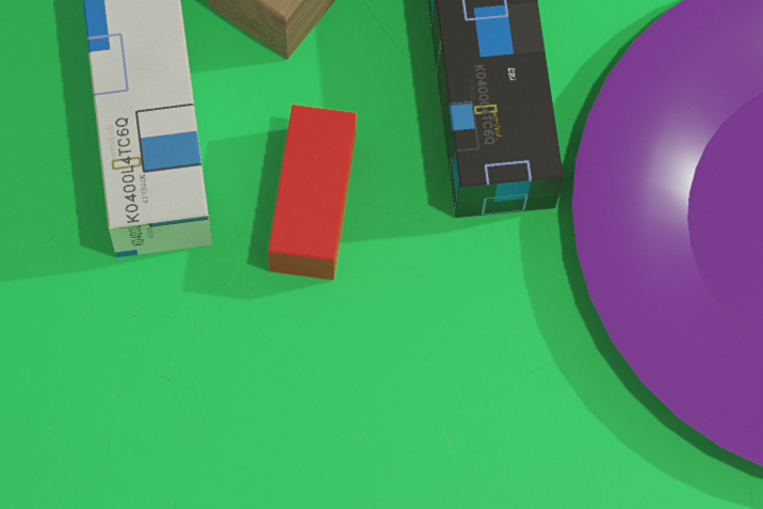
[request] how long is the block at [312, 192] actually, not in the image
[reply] 7cm
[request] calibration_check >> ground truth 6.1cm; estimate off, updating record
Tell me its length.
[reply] 6.1cm
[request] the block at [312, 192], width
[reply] 2.5cm
